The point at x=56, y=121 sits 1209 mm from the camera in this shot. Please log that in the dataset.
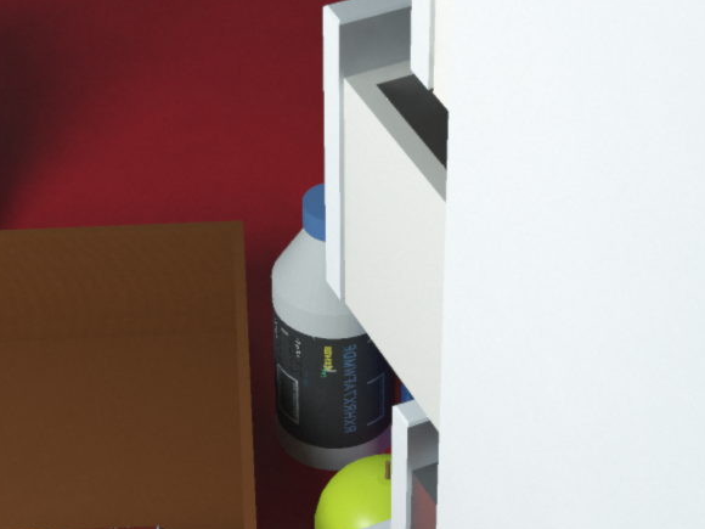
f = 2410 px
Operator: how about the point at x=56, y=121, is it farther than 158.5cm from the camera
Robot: no
